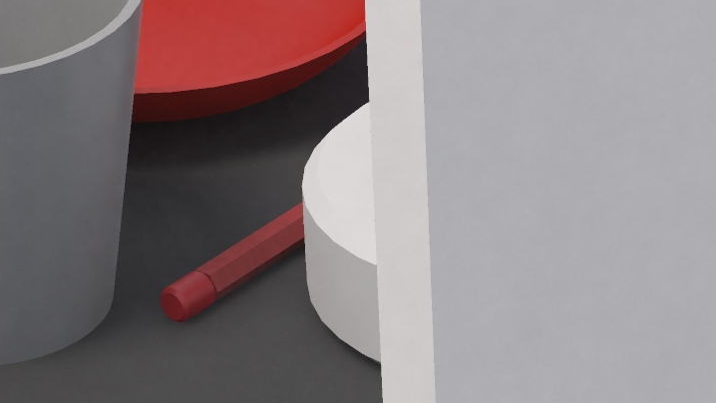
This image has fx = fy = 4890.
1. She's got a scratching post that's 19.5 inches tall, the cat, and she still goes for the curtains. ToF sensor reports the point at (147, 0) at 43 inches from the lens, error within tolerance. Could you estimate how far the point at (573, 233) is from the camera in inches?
~26.4 inches
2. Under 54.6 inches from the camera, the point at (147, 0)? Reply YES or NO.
YES
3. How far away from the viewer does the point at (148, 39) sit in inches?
~42.4 inches
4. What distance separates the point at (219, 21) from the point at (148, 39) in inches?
~0.7 inches
